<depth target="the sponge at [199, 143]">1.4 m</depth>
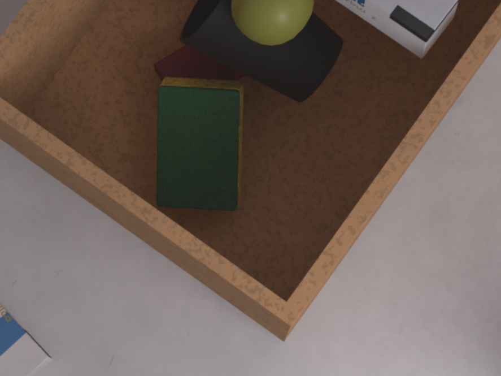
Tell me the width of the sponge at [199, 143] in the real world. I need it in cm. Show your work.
Distance = 140.0 cm (as stated)
Edge pixels: (157, 142), (241, 144)
Apparent span = sqrt((241 - 157)^2 + (144 - 142)^2) = 84 px
Focal length: about 2160 px
True span = distance * apparent span / focal length = 140.0 * 84 / 2160 = 5.4 cm
